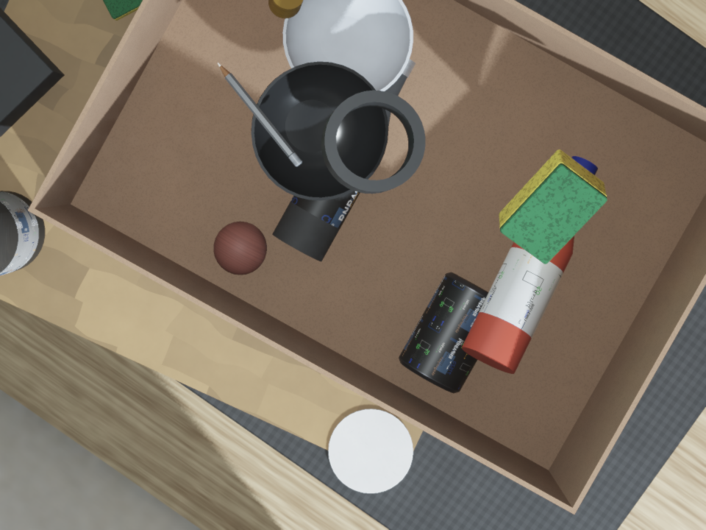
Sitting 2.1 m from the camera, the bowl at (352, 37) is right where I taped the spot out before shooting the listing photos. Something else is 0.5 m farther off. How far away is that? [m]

2.6 m

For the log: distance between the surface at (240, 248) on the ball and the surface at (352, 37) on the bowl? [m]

approx. 0.28 m

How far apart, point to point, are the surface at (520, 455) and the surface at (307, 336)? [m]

approx. 0.29 m

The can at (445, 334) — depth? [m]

approx. 2.07 m

